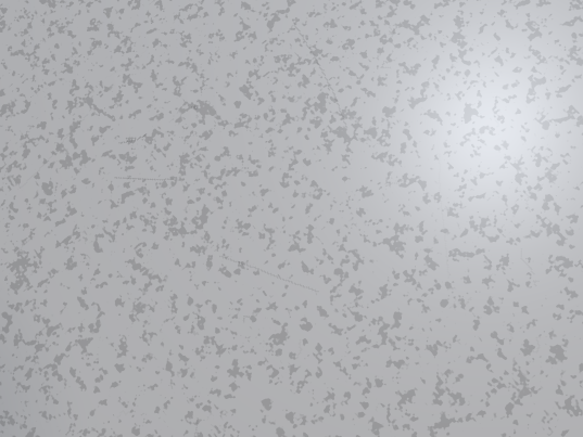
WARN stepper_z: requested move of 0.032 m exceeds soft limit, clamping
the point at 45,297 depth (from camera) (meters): 0.293
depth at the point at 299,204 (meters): 0.279
